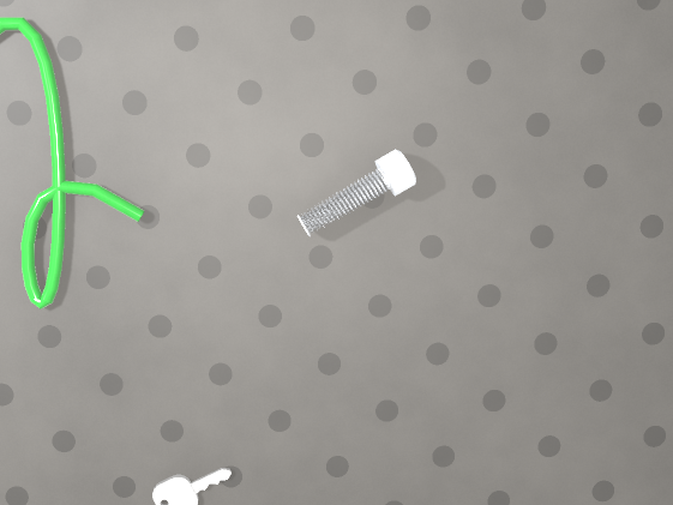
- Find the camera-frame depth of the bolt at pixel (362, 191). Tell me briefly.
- 14 inches from the camera.
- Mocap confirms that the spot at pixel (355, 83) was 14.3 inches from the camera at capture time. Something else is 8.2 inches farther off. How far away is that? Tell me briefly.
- That would be 22.5 inches.
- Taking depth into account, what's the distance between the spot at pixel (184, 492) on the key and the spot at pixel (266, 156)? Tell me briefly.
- Straight line: 6.7 inches.
